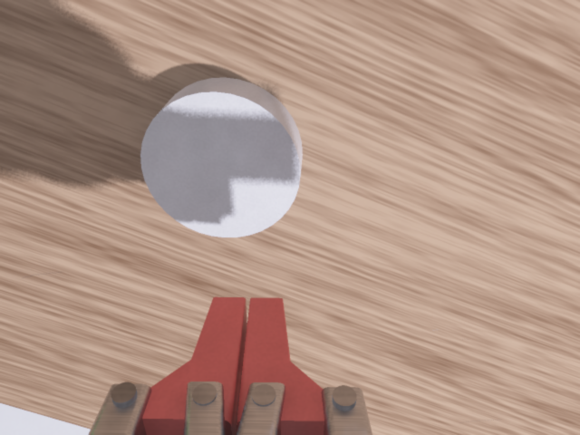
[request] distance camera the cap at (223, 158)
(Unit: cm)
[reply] It's roughly 15.2cm from the lens.
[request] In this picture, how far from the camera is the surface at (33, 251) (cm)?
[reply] It's about 19.7cm away.
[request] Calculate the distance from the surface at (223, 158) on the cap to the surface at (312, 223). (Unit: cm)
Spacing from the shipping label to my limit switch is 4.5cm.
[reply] I get 4.7cm.
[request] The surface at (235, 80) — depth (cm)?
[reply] 15.2cm, roughly.
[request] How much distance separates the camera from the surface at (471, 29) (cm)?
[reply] Its depth is about 14.2cm.
